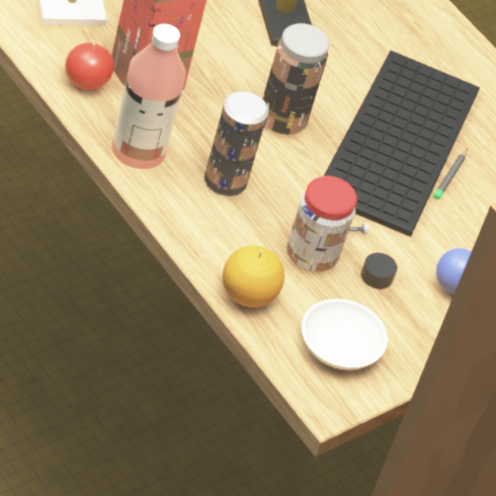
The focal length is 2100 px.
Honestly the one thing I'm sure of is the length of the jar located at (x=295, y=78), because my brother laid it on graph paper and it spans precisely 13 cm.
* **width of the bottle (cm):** 6
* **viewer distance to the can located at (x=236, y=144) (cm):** 221
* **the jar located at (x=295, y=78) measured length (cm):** 13
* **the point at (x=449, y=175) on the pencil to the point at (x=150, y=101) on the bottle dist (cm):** 37
